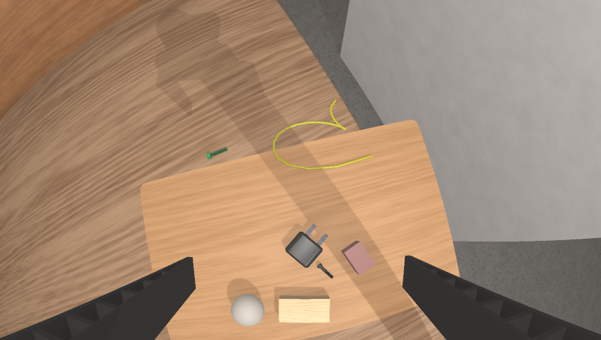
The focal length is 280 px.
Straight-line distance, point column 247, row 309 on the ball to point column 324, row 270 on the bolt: 12.3 cm.
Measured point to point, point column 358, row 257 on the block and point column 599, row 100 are 48 cm apart.
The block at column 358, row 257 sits 35.6 cm from the camera.
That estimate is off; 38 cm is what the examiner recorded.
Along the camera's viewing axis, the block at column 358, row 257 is 38 cm out.
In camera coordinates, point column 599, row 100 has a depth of 26.6 cm.
